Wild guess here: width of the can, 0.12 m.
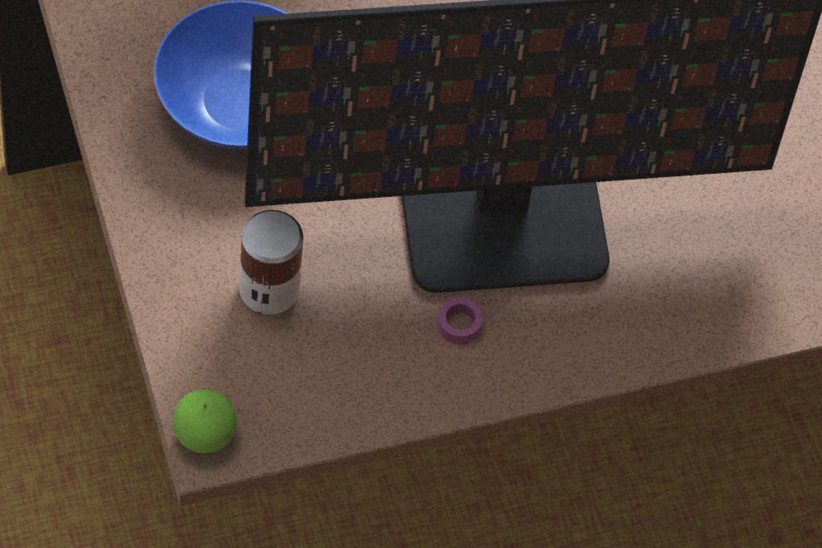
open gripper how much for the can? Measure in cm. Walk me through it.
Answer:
Distance ≈ 345.5 cm
Endpoints: (241, 260), (301, 263)
Size in pixels = √((301 − 241)² + (263 − 260)²) = 60 px
Focal length ≈ 3230 px
True size = distance × size in pixels / focal length = 345.5 × 60 / 3230 = 6.4 cm
